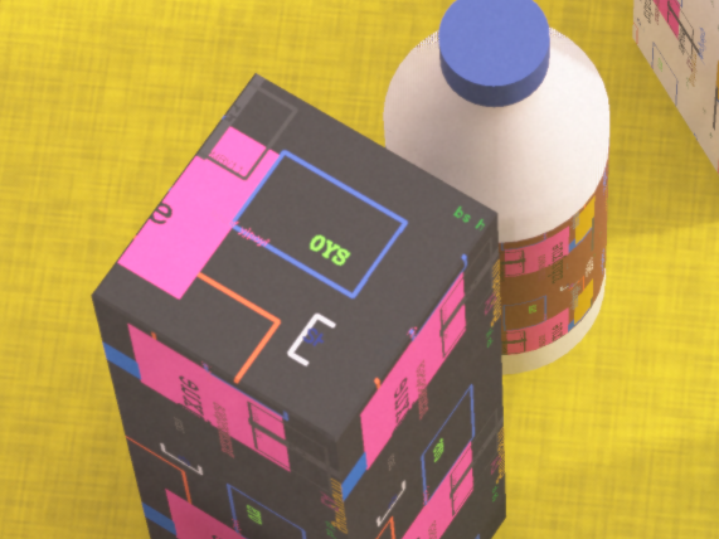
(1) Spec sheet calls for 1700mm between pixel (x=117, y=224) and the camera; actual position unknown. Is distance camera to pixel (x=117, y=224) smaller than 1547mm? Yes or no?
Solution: Yes
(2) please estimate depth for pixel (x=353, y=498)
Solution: 1100mm
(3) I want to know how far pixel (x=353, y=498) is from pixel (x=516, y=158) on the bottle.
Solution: 128mm
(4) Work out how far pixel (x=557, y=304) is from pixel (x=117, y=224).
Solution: 147mm
